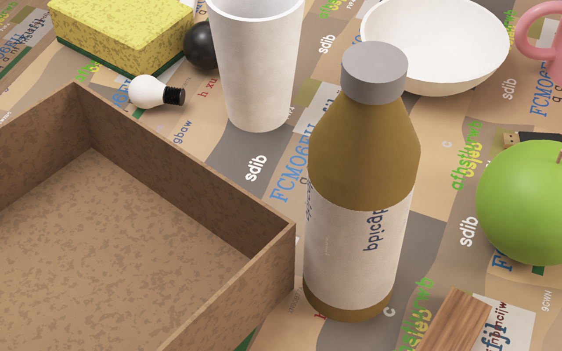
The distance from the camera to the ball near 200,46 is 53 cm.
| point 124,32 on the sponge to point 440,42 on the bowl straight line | 24.1 cm |
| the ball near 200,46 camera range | 53 cm |
